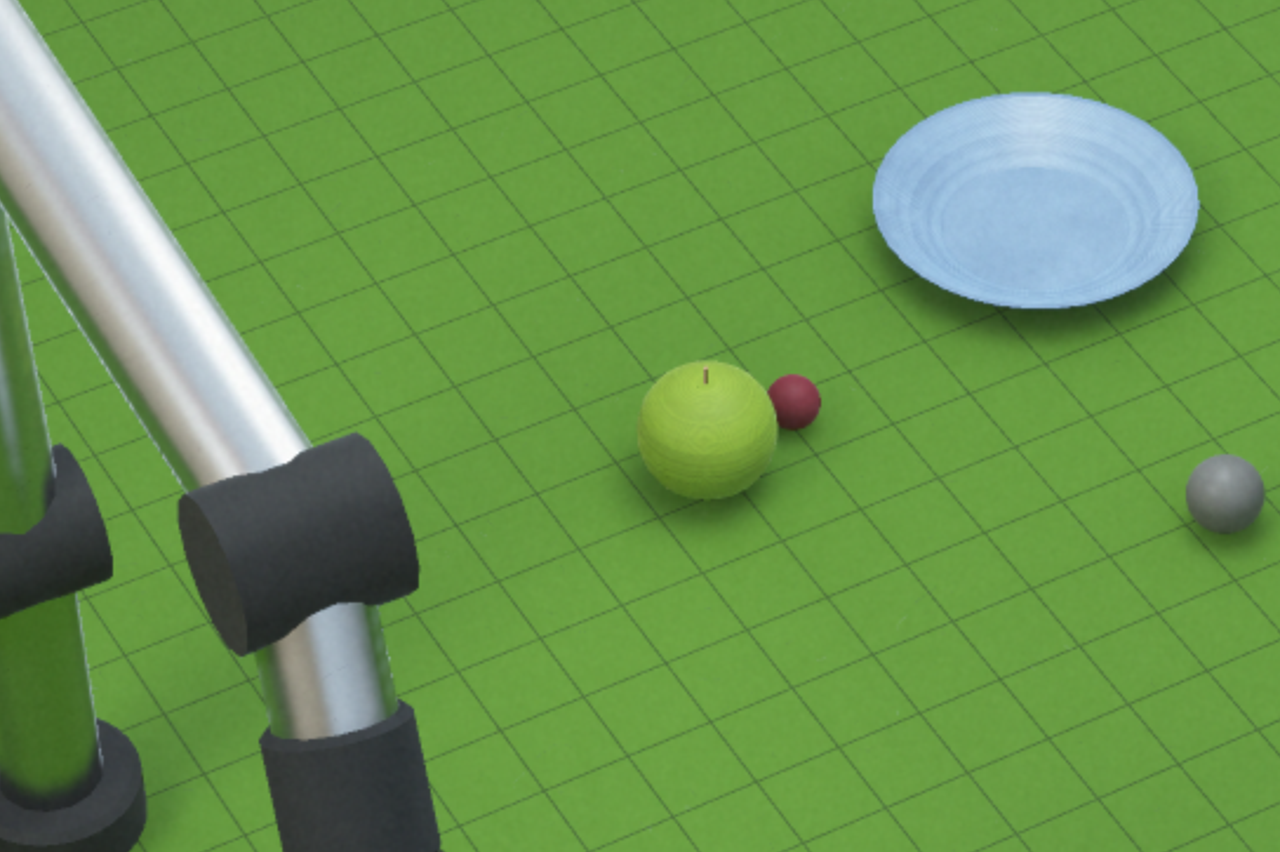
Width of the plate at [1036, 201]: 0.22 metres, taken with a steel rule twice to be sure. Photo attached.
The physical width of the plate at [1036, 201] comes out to 0.22 metres.
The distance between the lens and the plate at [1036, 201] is 3.63 metres.
